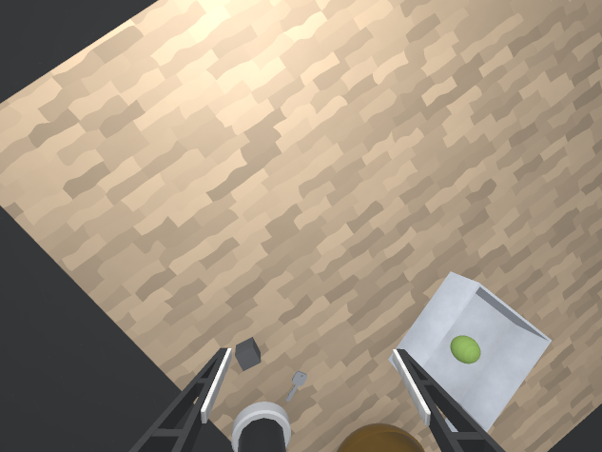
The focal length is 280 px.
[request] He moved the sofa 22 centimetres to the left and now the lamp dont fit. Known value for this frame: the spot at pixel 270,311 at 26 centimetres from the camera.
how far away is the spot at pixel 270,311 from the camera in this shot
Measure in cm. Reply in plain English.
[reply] It's 26 centimeters away.
